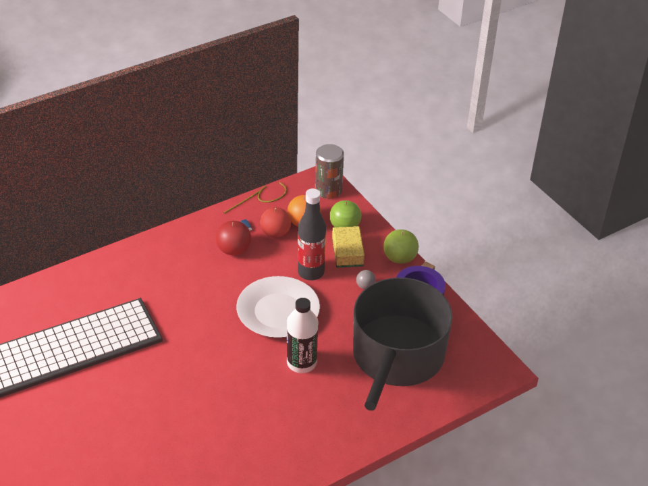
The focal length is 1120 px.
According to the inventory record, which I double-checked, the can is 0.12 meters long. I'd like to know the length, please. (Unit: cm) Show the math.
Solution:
Physical size = 12.0 cm (from the question)
So the length is 12.0 cm.
